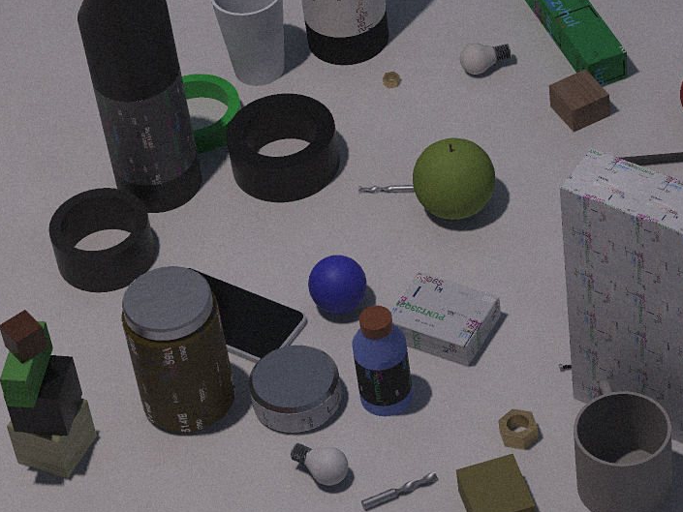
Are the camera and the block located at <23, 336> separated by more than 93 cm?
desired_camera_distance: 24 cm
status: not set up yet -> Yes
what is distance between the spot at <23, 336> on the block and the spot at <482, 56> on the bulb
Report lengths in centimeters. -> 66 cm
